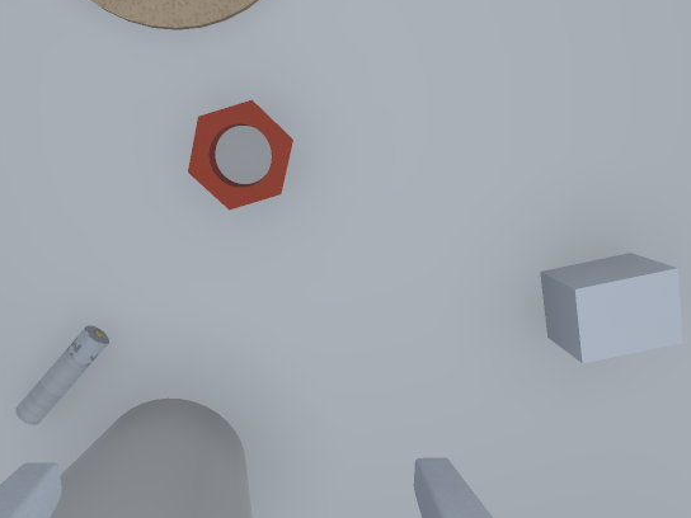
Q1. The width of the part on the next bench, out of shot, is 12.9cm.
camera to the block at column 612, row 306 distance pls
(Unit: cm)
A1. 20.6cm, roughly.

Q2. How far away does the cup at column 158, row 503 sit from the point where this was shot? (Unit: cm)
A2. 14.6cm, roughly.

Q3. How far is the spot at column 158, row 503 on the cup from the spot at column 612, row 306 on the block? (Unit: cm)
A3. 15.9cm or so.

